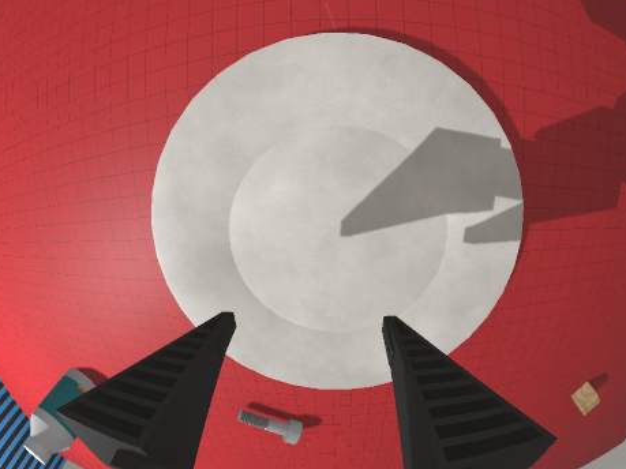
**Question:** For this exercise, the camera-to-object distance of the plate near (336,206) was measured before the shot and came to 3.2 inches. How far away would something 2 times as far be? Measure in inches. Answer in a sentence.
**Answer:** It works out to 6.4 inches.

